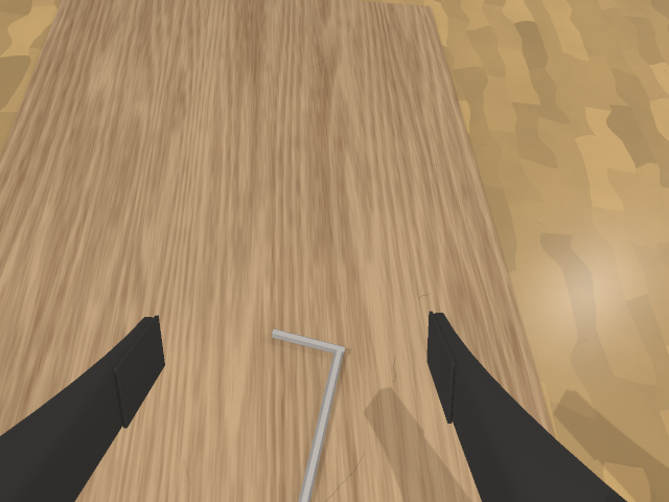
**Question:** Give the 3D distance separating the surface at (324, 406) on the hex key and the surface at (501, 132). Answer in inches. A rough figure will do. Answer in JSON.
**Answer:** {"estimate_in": 7}

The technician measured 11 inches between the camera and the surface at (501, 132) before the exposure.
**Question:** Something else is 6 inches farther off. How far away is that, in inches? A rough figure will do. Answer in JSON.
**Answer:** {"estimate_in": 17}

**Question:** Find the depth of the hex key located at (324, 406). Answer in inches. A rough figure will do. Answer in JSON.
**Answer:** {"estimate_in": 7}

